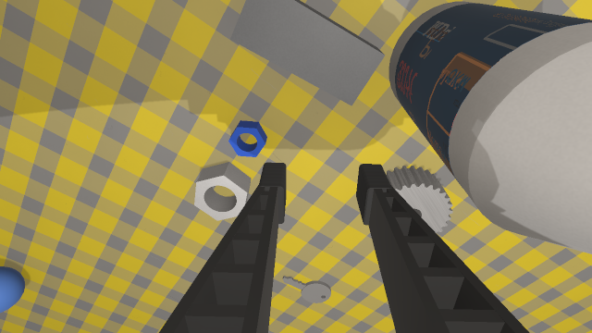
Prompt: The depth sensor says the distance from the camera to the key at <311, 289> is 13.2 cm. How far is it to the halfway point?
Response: 6.6 cm

